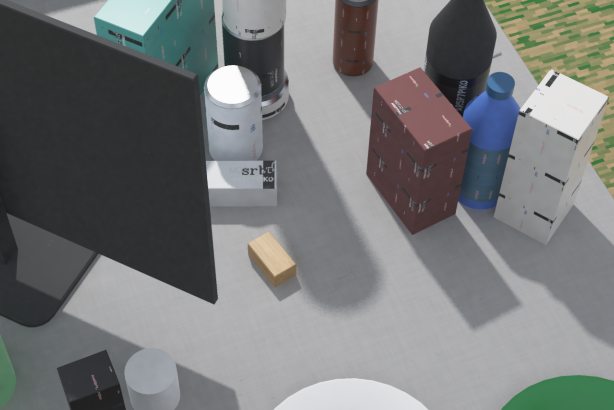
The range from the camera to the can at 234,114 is 140cm.
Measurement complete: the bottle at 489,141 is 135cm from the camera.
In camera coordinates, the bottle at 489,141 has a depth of 135cm.
